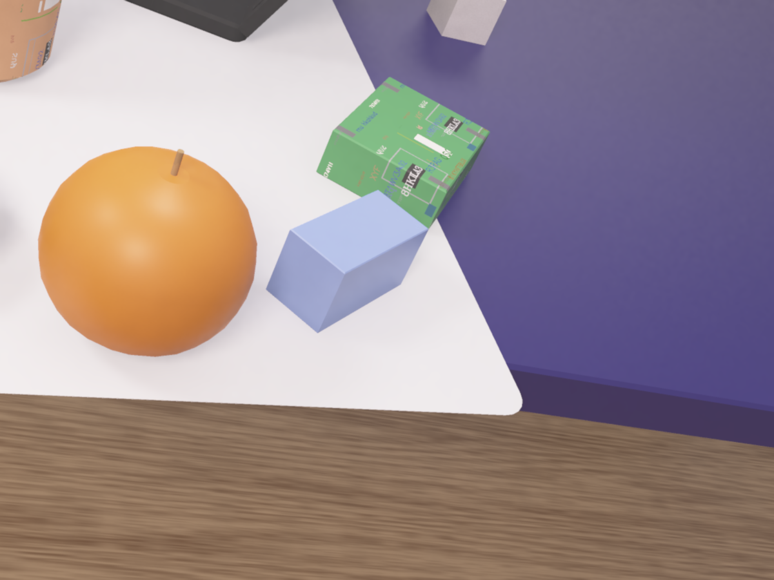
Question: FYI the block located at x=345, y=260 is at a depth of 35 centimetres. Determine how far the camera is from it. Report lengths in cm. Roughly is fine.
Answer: 35

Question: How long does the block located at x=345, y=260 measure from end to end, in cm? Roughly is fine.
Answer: 6

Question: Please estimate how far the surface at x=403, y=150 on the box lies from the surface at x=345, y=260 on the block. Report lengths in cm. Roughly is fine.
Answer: 10

